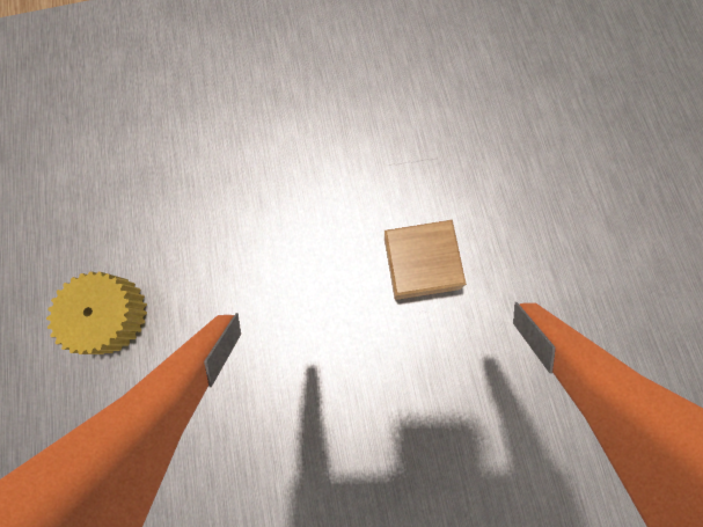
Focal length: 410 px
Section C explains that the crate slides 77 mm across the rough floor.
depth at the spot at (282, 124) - 283 mm
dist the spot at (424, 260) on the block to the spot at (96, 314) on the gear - 193 mm
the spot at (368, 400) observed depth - 241 mm
